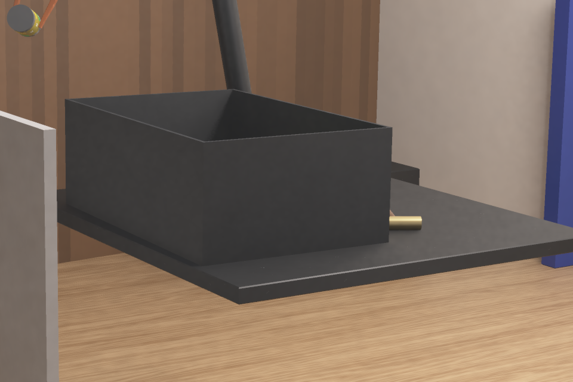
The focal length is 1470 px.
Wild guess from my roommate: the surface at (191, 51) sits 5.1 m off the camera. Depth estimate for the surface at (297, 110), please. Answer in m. About 3.01 metres.
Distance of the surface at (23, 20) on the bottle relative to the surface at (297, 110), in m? About 0.6 metres.
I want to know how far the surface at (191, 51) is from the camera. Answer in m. About 5.9 metres.
